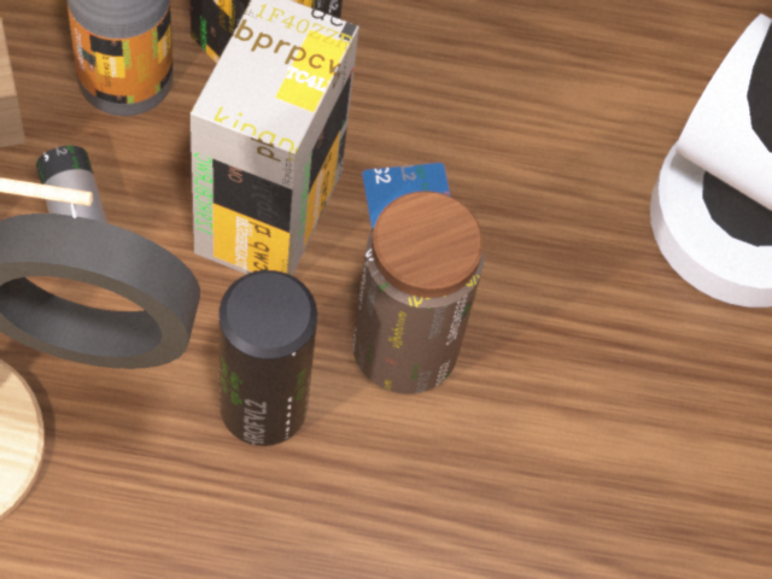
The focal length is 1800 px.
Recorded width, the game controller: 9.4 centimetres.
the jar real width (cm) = 6
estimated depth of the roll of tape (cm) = 76
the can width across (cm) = 5
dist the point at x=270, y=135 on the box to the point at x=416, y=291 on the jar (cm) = 12
